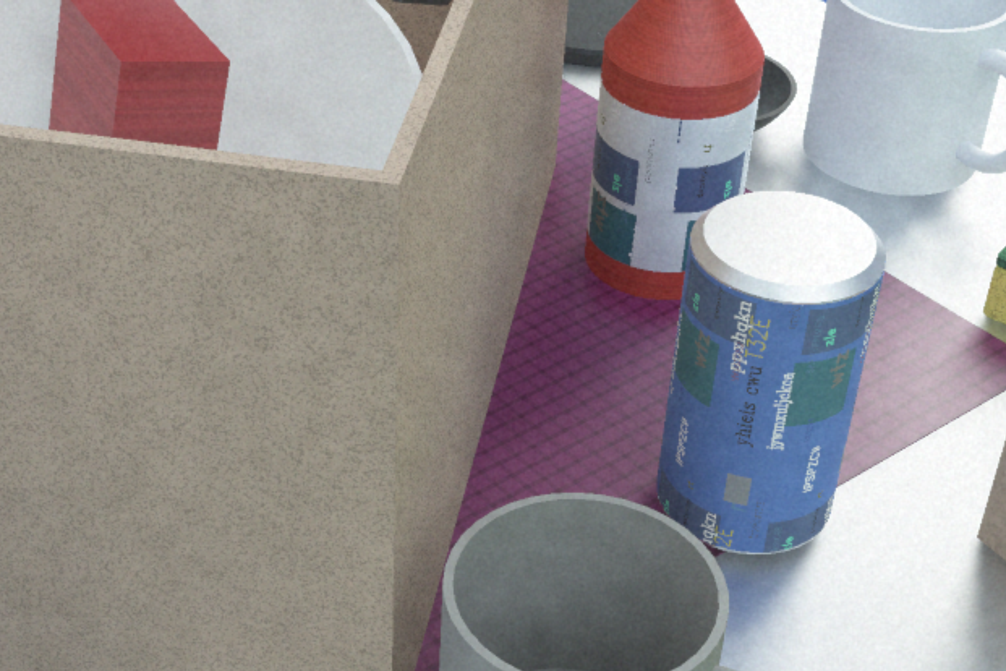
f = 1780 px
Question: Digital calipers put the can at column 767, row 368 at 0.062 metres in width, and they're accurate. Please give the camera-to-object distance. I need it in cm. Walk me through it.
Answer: True span = 6.2 cm (from the question)
Edge pixels: (675, 354), (856, 390)
Span in the image = √((856 - 675)² + (390 - 354)²) = 185 px
Distance = focal length · true span / span in the image = 1780 · 6.2 / 185 = 59.7 cm
